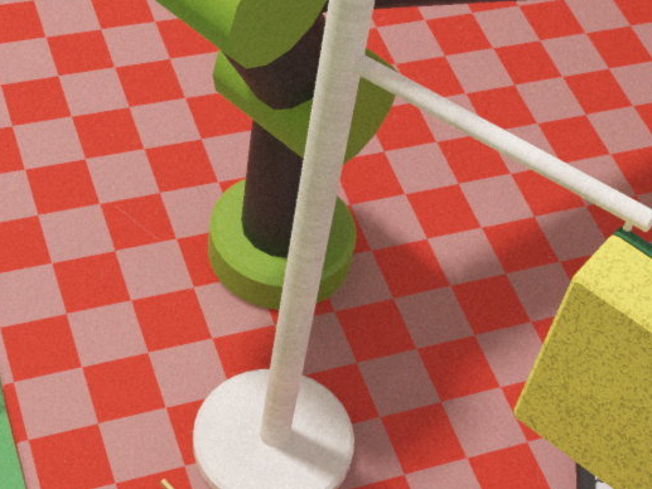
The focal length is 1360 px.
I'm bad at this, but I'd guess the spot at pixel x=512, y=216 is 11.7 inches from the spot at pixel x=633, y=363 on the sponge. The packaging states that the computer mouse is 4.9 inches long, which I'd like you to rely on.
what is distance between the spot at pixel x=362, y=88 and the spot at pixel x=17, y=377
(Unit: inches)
11.9 inches

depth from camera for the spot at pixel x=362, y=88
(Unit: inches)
32.2 inches

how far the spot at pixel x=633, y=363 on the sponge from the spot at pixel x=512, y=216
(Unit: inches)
19.3 inches

